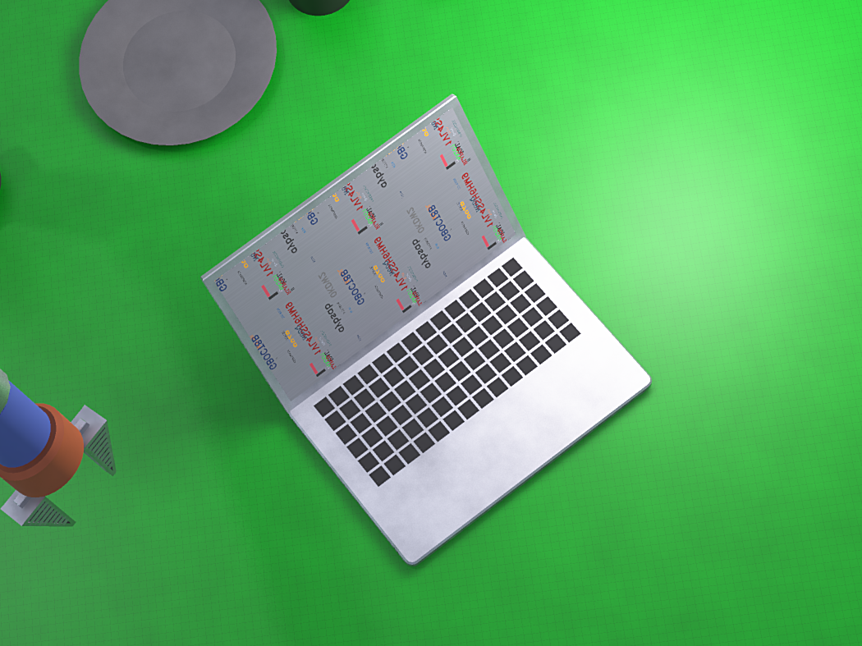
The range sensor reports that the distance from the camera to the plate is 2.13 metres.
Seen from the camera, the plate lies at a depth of 2.13 metres.
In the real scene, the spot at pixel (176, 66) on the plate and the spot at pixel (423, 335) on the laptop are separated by 0.44 metres, point to point.
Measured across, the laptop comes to 0.31 metres.
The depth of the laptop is 1.96 metres.
